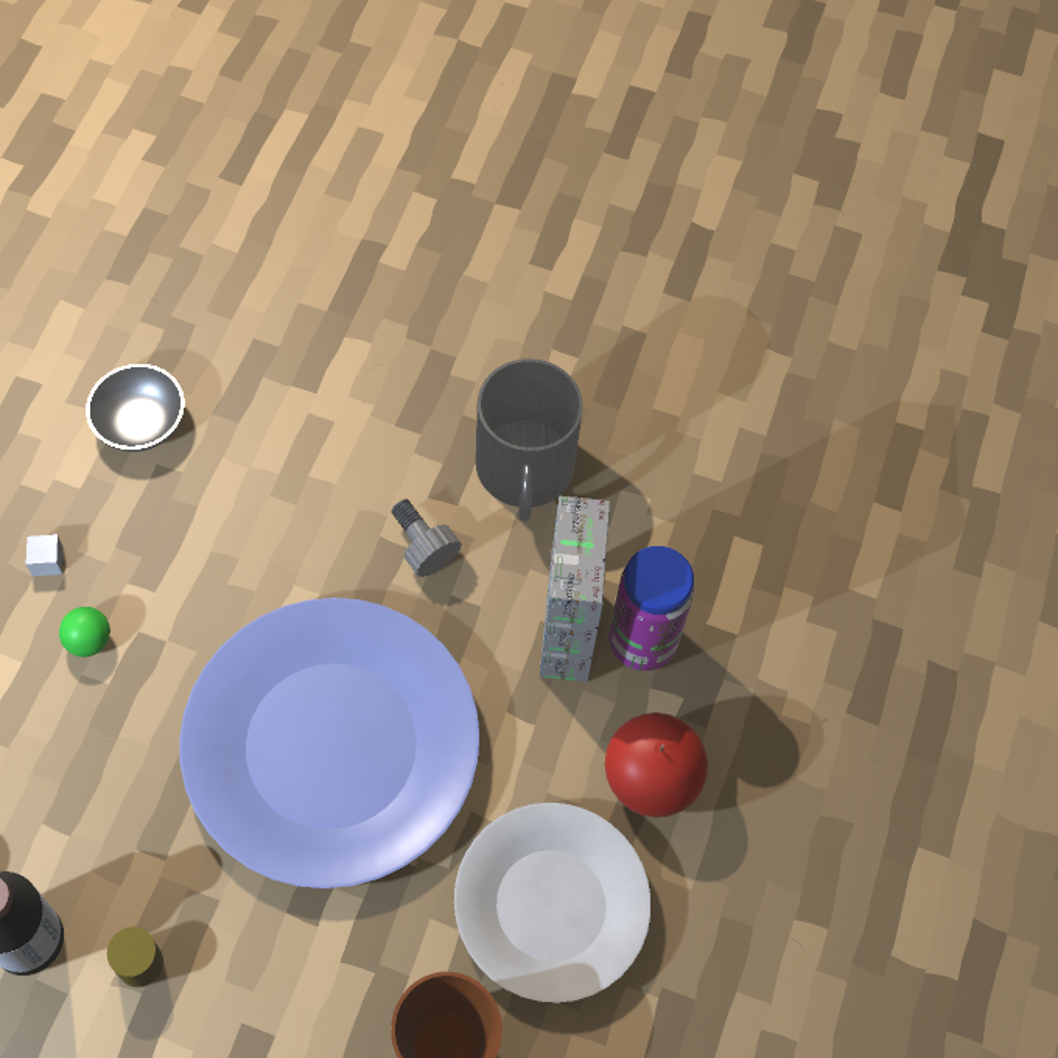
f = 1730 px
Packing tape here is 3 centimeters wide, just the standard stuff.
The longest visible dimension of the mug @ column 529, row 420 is 14 centimeters.
